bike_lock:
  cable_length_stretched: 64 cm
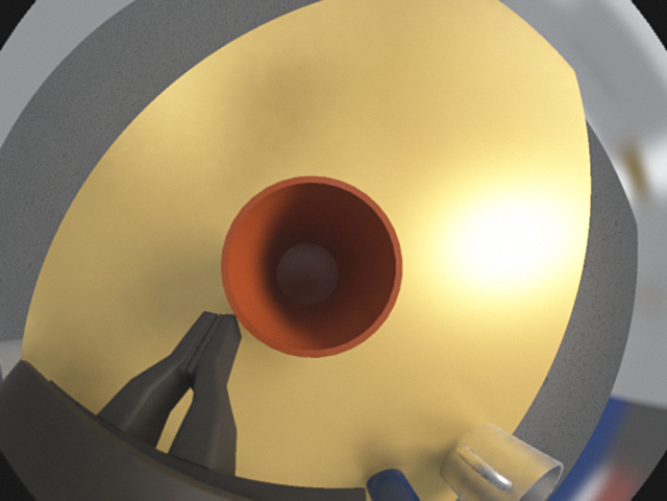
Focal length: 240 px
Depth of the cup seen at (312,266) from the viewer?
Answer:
17 cm.
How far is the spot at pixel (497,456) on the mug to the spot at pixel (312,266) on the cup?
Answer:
23 cm.
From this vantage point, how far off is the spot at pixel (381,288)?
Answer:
10 cm.
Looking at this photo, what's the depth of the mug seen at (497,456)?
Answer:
12 cm.
